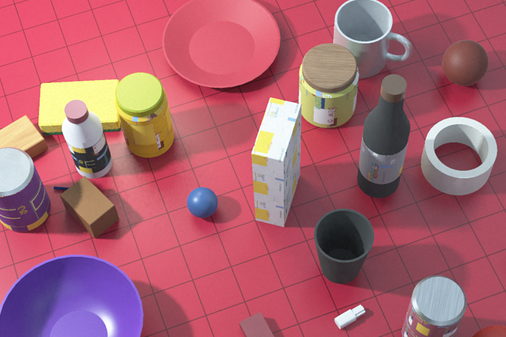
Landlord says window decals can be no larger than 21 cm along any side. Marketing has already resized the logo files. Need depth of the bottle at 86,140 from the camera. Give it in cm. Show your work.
Physical size ≈ 5.1 cm
Opposite edges: (67, 144), (103, 132)
Apparent size = √((103 − 67)² + (144 − 132)²) = 38 px
Focal length ≈ 980 px
Distance from the camera = focal length × physical size / apparent size = 980 × 5.1 / 38 = 131.5 cm
